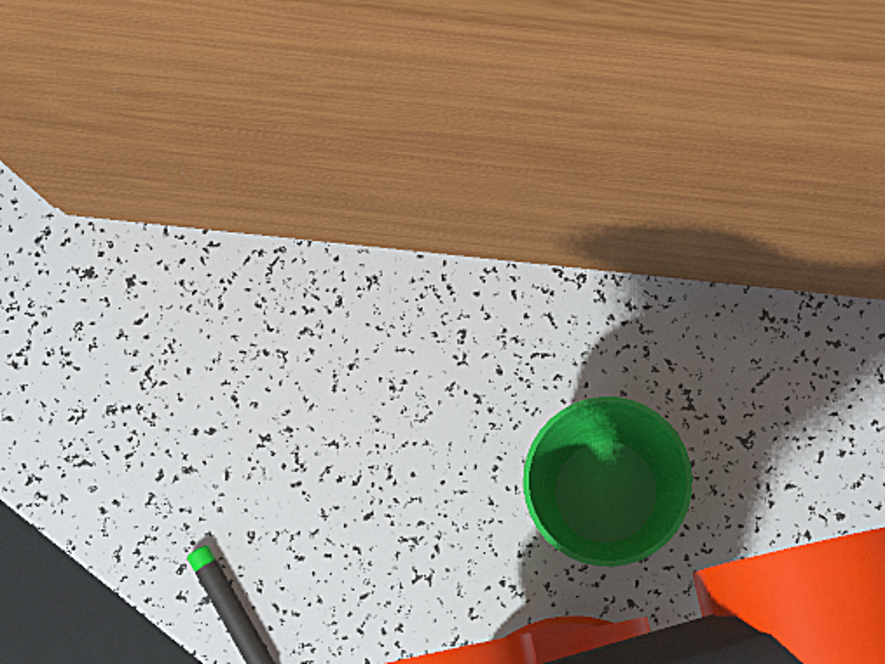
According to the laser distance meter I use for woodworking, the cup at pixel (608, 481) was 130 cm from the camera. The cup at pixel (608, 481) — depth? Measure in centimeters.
130
